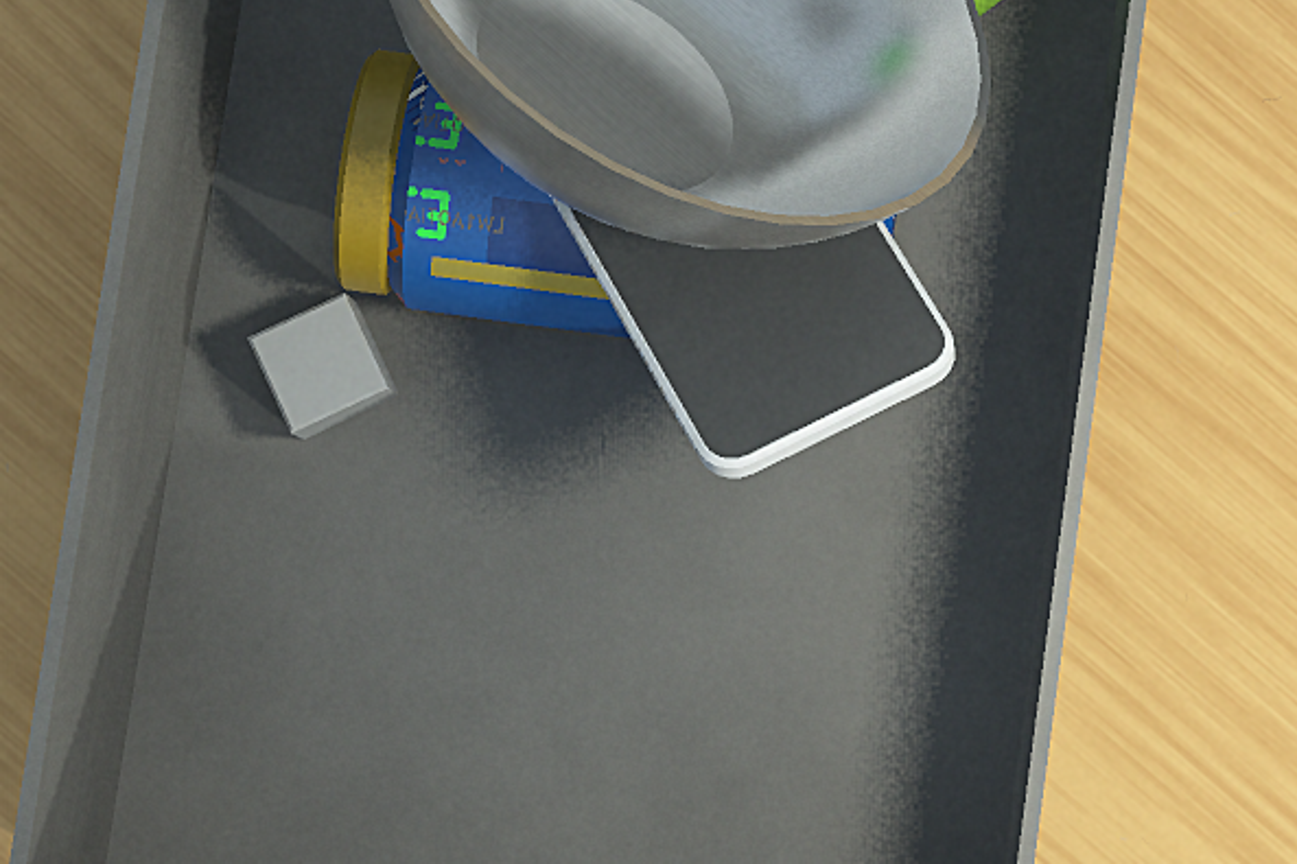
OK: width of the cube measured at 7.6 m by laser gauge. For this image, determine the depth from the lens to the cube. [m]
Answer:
1.21 m, roughly.
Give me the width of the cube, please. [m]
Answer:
About 0.03 m, going by the photo. Is 7.6 m a typo?
